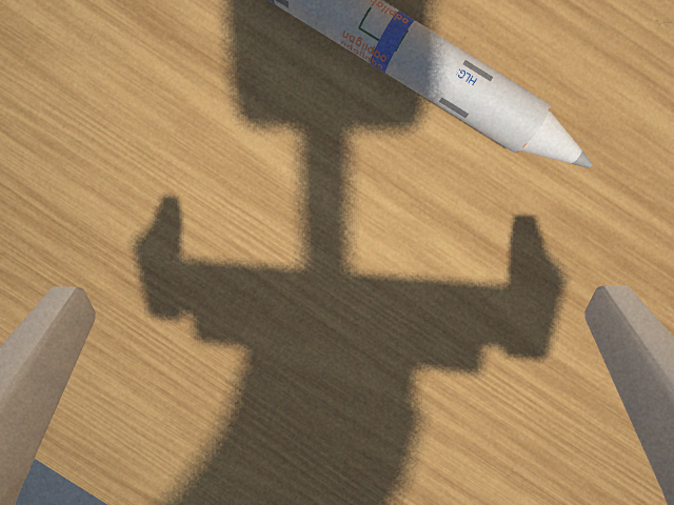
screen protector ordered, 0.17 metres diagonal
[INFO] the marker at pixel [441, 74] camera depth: 0.13 metres
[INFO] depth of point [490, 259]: 0.16 metres
